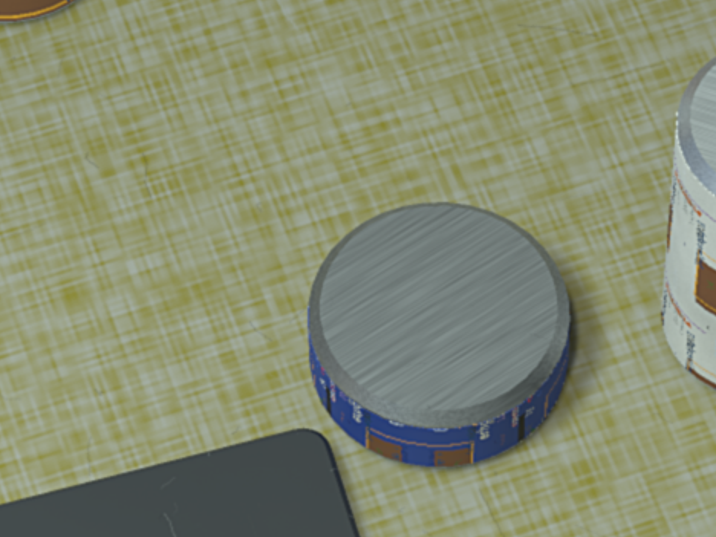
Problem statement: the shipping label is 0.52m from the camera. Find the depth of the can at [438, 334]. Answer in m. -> ~1.52m
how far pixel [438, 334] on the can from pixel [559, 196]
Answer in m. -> ~0.09m
